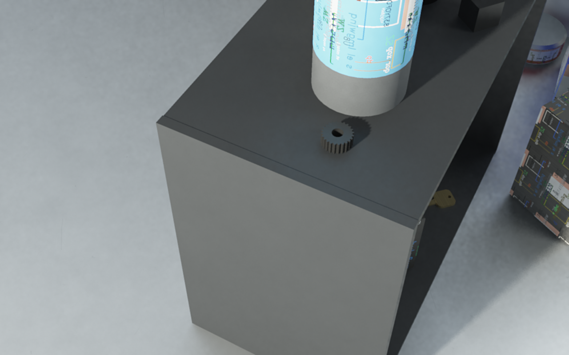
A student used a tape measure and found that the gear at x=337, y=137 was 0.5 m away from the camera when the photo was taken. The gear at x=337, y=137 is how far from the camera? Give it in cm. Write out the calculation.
Distance from the camera = 50.0 cm (as stated)
No estimate is needed, so the answer is 50.0 cm.
